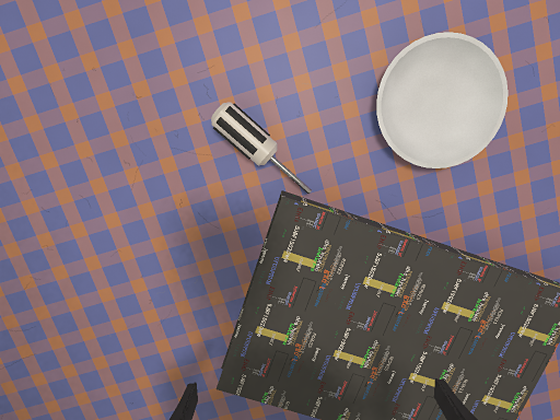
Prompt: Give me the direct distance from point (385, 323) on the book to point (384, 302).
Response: 1.6 cm

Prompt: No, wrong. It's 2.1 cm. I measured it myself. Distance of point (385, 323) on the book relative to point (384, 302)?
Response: 2.1 cm

